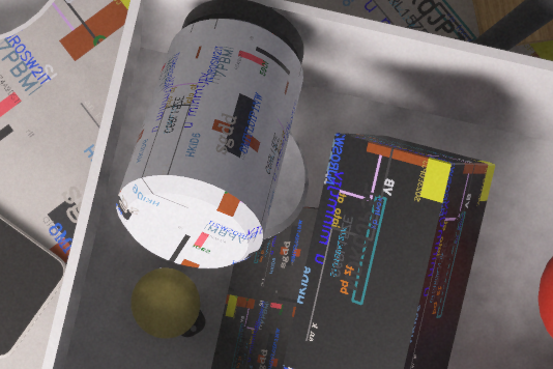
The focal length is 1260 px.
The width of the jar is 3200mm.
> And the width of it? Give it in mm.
3200mm can't be right. It looks like about 71mm.
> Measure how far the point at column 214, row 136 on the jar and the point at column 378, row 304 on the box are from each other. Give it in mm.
135mm
